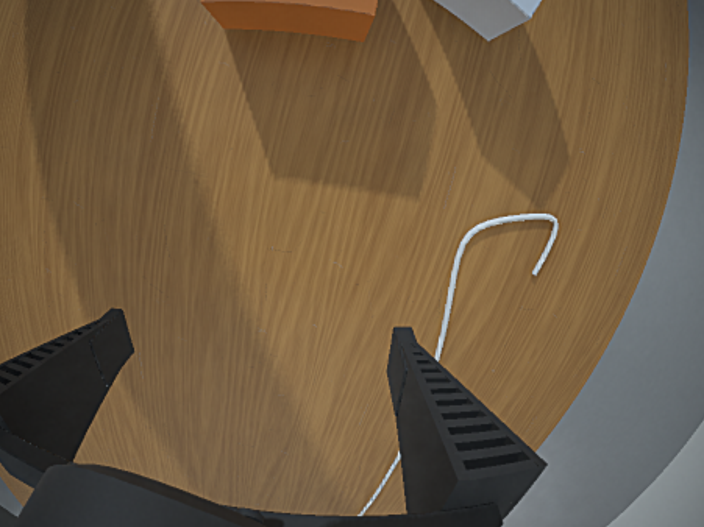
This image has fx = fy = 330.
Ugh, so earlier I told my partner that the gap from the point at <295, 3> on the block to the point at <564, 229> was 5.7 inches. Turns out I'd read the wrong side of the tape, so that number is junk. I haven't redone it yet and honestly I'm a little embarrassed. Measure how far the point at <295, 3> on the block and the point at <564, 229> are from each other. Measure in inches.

7.4 inches.

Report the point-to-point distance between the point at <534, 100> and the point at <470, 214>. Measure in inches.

3 inches.

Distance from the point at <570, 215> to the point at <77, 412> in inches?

10.1 inches.

